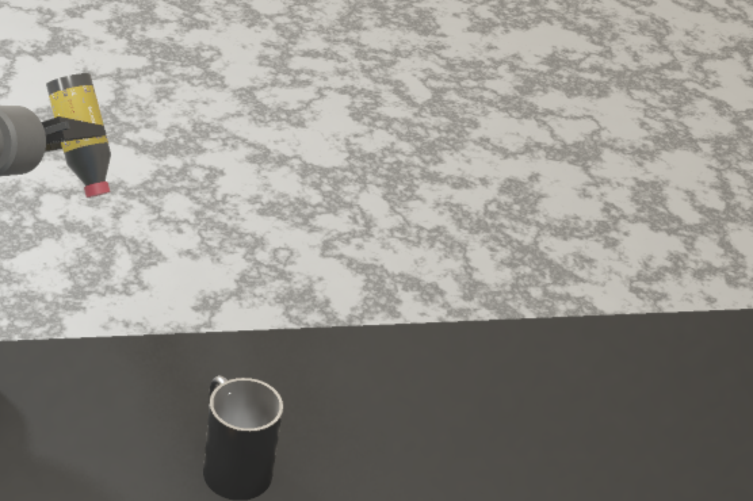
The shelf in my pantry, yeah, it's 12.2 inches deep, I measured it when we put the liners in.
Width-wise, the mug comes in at 2.7 inches.
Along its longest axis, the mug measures 4.8 inches.
